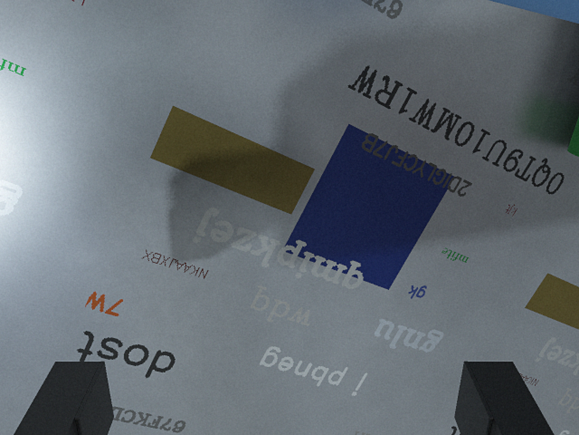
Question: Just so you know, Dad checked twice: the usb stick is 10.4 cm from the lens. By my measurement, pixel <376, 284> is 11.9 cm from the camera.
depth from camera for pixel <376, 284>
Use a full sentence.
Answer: Pixel <376, 284> sits 11.9 cm from the camera.

